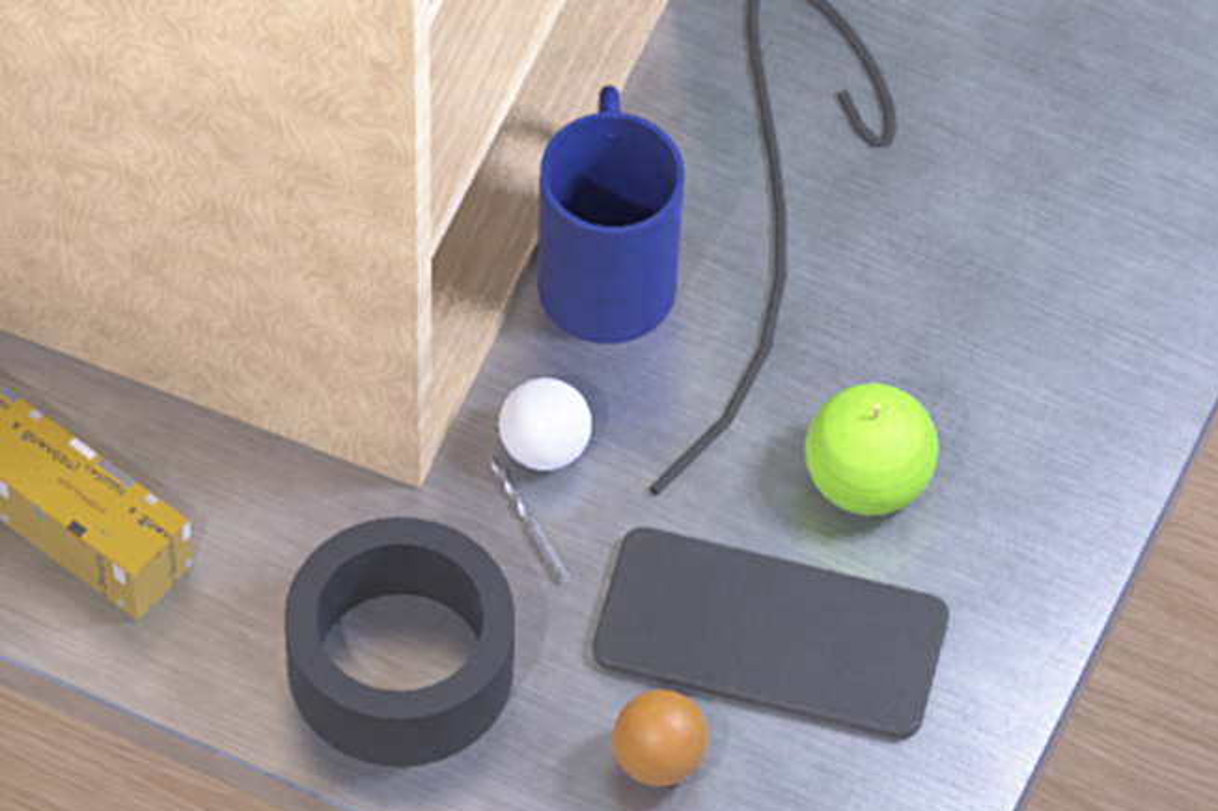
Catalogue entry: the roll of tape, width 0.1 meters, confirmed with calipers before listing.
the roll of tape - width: 0.1 meters.
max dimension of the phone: 0.15 meters.
